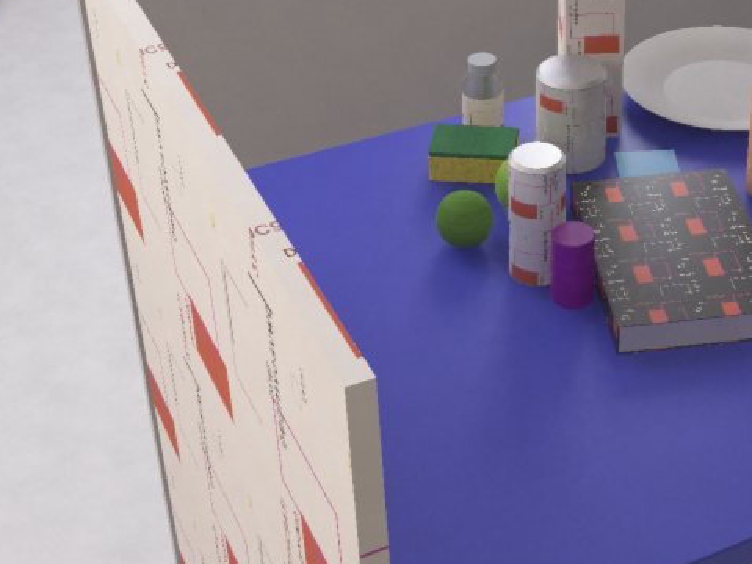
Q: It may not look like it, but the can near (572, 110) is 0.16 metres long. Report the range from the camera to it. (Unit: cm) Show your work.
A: Actual size = 16.0 cm (from the question)
Edge pixels: (571, 54), (571, 174)
Apparent size = 174 - 54 = 120 px
Focal length ≈ 1550 px
Distance from the camera = focal length × actual size / apparent size = 1550 × 16.0 / 120 = 206.7 cm
